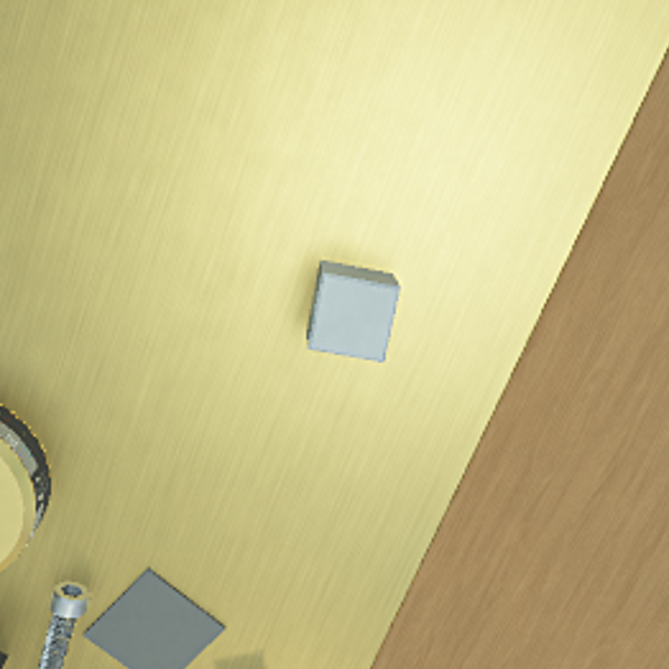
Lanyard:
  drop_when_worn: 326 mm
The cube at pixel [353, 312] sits 372 mm from the camera.
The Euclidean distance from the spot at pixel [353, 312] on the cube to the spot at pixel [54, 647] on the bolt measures 225 mm.
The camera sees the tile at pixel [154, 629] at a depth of 439 mm.
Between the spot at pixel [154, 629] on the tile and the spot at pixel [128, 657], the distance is 22 mm.
